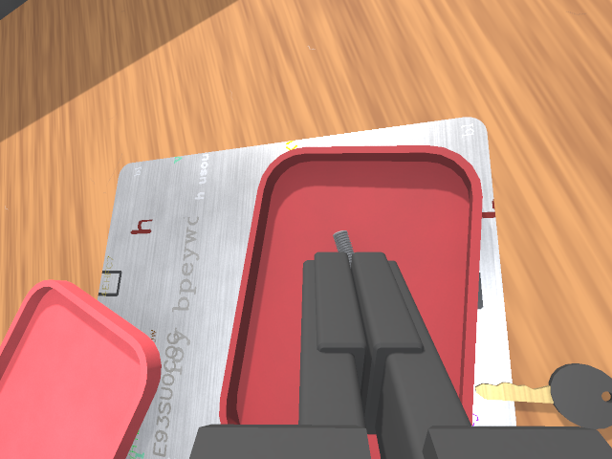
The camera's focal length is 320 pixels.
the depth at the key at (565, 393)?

about 12.7 cm

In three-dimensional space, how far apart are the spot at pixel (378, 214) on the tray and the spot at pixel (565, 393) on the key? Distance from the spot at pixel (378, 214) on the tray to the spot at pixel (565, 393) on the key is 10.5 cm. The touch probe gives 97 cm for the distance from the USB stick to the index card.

10.5 cm

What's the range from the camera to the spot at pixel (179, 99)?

about 23.6 cm

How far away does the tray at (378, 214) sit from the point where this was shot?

about 16.6 cm

